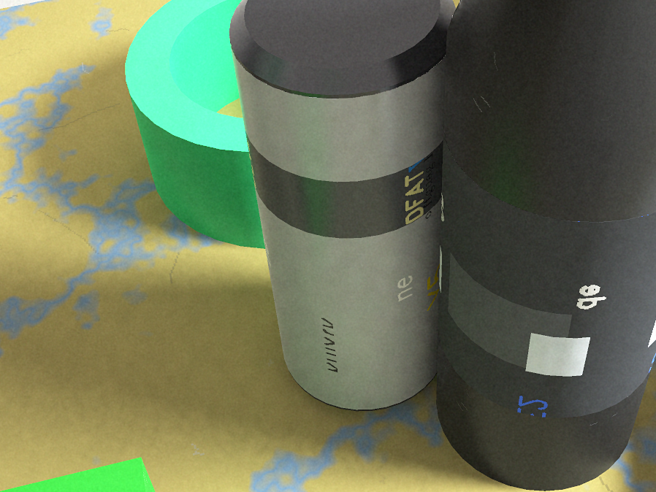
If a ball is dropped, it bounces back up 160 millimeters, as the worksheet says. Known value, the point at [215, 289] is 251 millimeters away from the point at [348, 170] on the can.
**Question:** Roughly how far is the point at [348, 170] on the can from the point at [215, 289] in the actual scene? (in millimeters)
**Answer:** 251 millimeters

